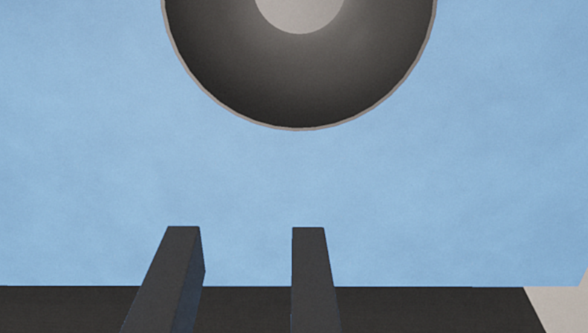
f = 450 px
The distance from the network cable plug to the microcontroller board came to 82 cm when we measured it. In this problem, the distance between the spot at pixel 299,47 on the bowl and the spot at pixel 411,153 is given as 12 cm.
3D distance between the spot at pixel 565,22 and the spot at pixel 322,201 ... 21 cm
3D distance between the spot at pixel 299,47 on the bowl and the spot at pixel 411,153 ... 12 cm
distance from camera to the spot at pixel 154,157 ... 35 cm
